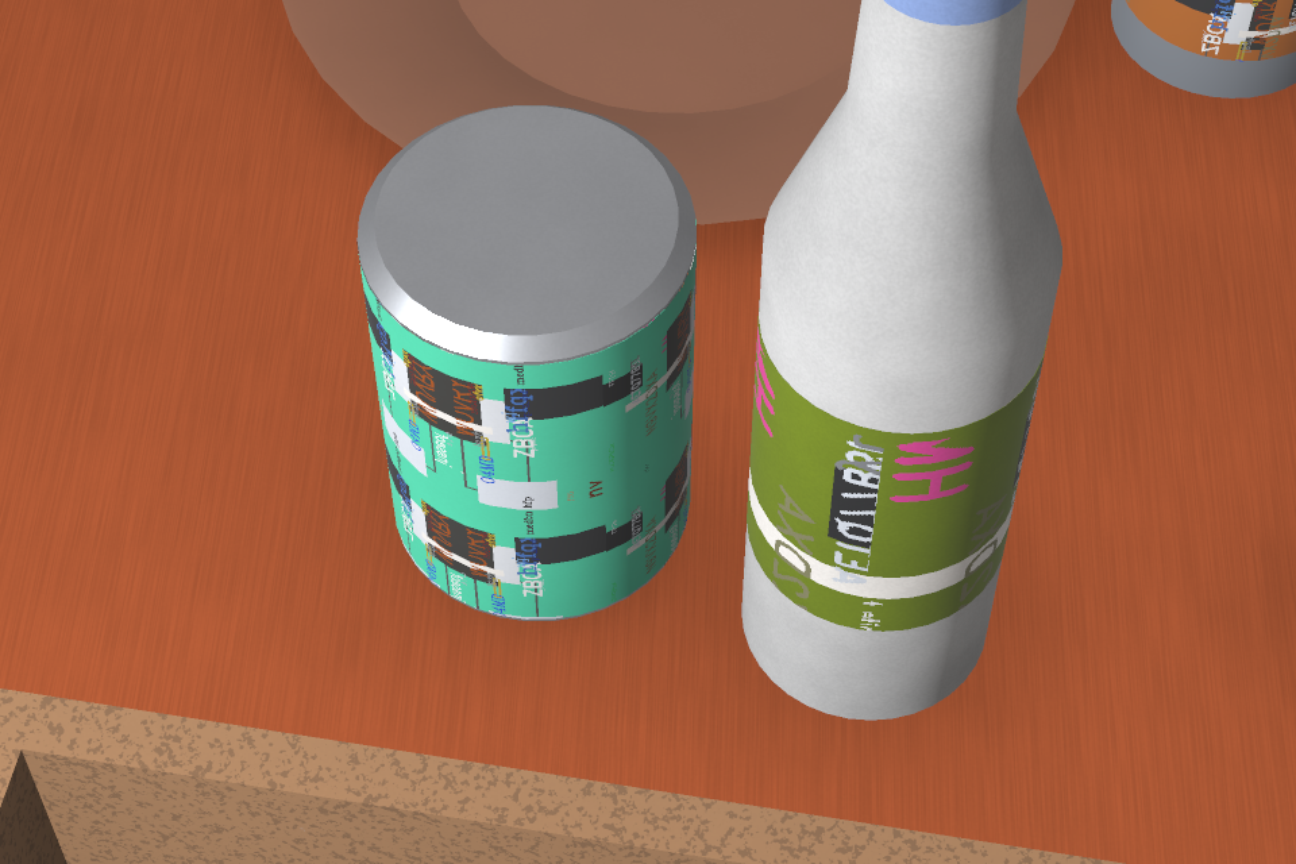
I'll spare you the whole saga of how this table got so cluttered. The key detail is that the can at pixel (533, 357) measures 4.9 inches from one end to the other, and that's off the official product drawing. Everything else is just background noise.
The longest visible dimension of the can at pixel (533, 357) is 4.9 inches.
